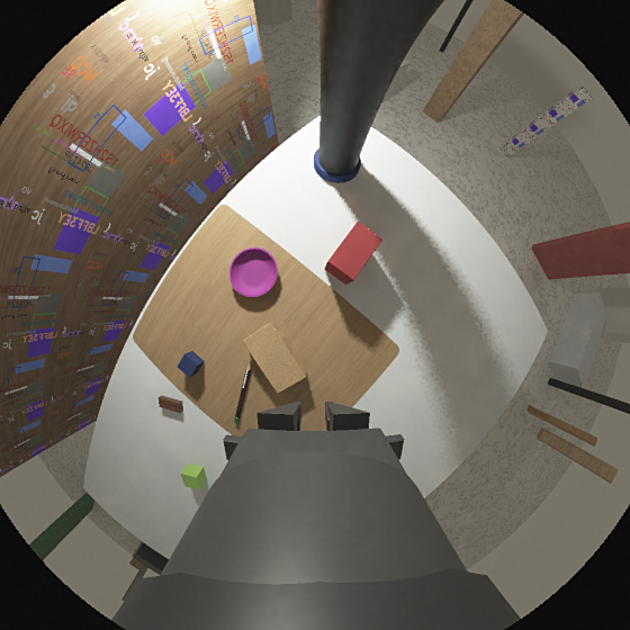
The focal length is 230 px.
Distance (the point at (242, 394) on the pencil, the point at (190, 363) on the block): 0.107m
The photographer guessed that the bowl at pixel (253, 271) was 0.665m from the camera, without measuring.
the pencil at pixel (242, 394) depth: 0.377m
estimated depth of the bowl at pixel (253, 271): 0.374m
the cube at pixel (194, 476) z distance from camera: 0.352m
